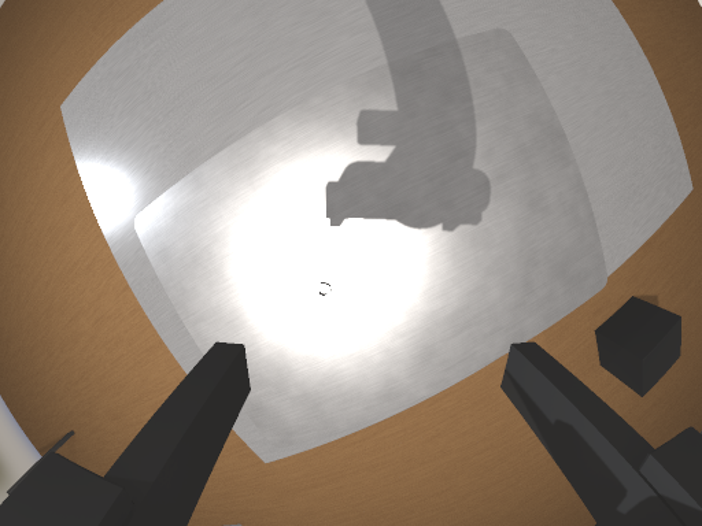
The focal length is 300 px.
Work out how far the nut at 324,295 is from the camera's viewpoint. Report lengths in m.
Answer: 0.331 metres.
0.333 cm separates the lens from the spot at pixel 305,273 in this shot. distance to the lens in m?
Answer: 0.333 cm can't be right. It looks like about 0.333 metres.
